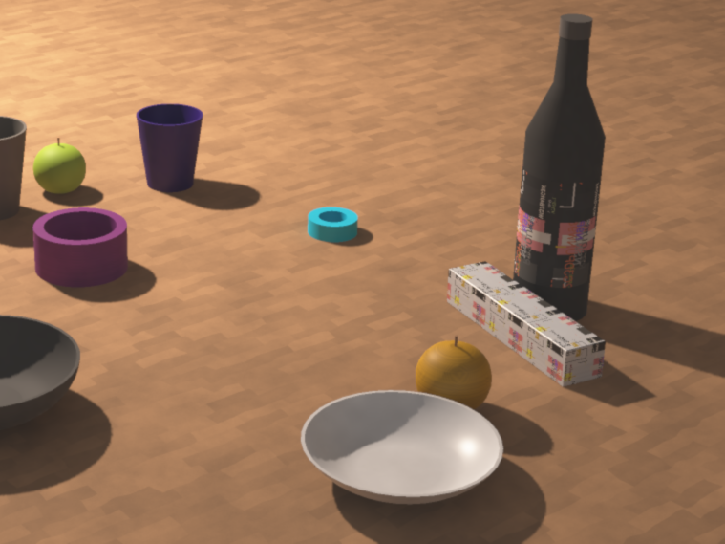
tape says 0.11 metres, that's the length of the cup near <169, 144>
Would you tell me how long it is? 0.11 metres
